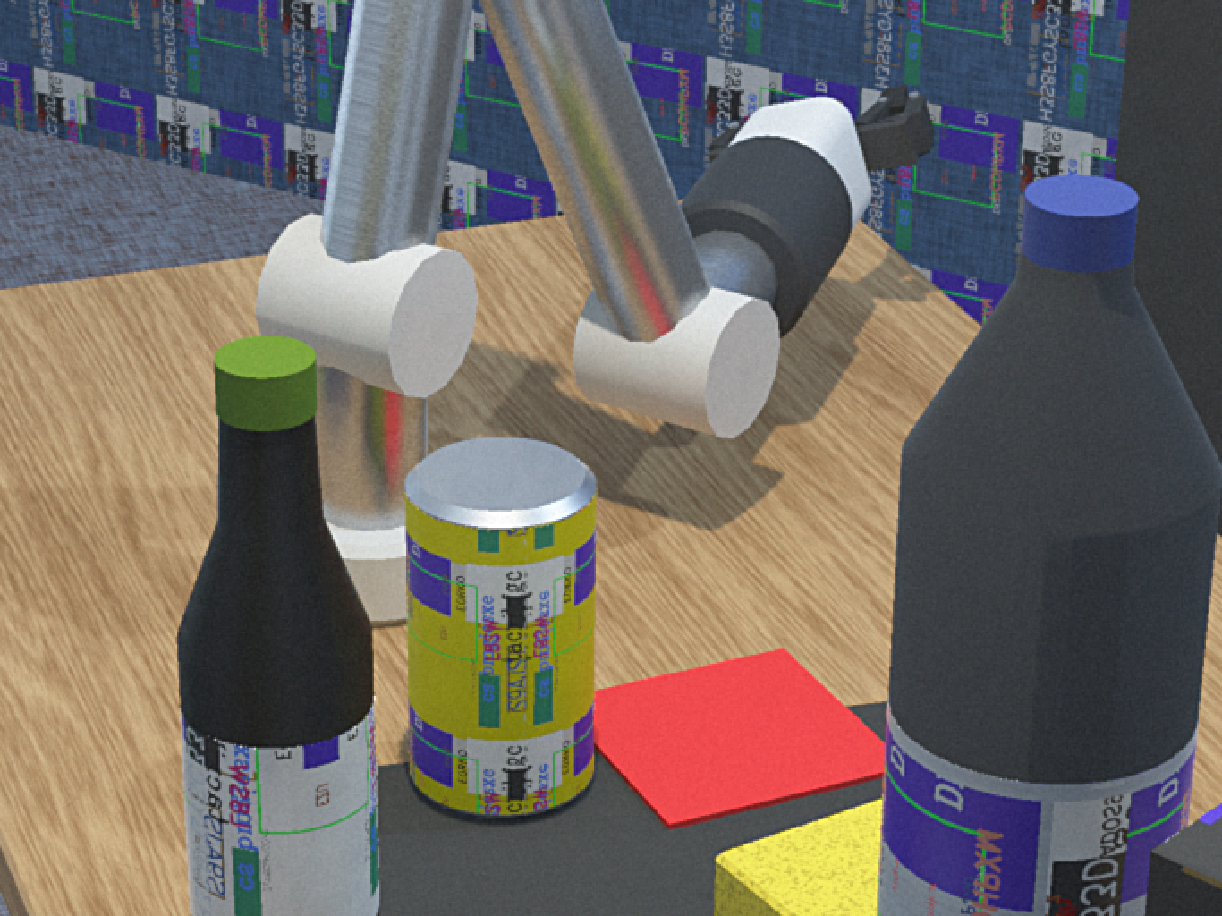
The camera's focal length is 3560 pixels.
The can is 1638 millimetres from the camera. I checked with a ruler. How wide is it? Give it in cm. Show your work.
Depth ~ 163.8 cm (your figure)
Edges: (408, 628), (594, 628)
Apparent size = 594 - 408 = 186 px
Physical size = depth * apparent size / focal length = 163.8 * 186 / 3560 = 8.6 cm
